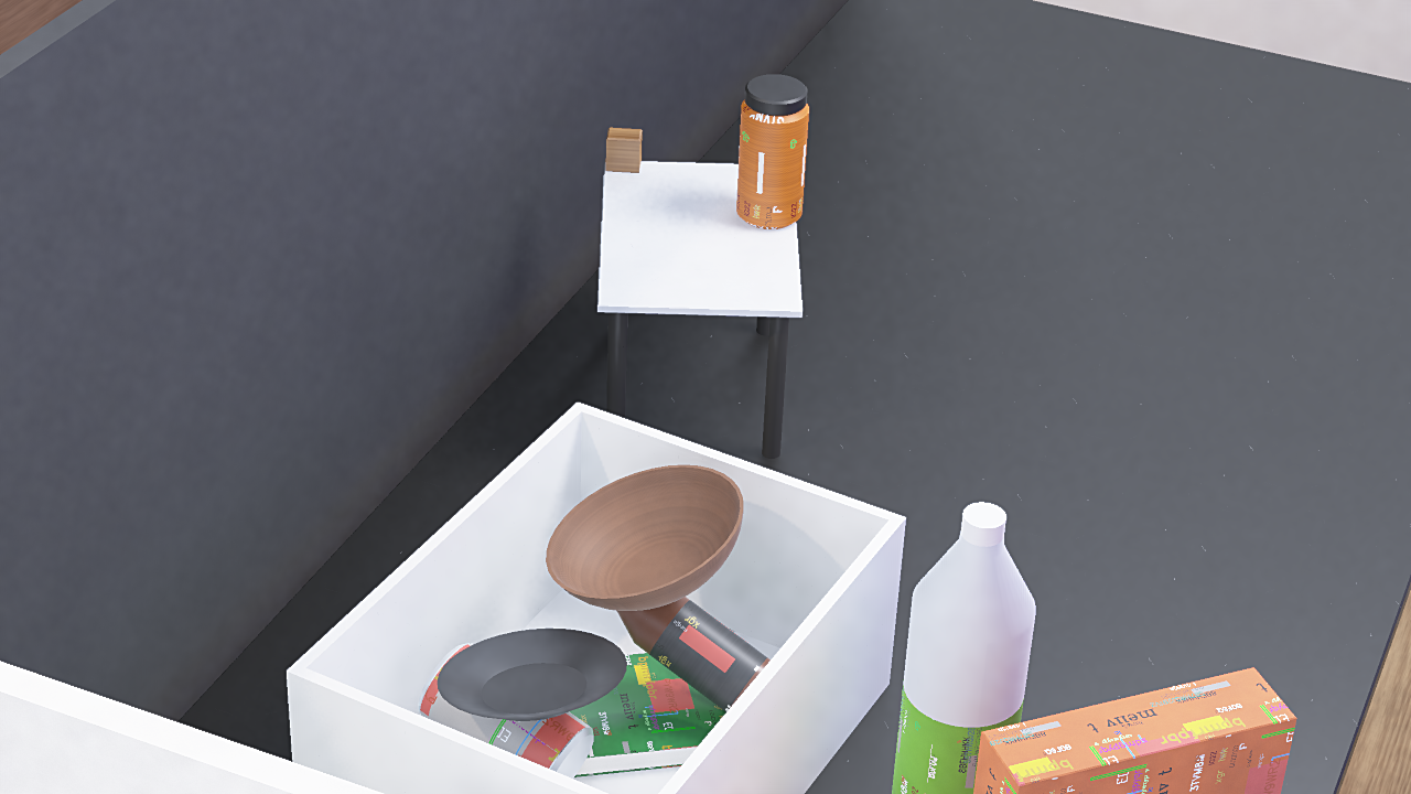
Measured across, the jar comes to 0.06 m.
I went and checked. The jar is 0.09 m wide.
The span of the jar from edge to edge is 0.09 m.
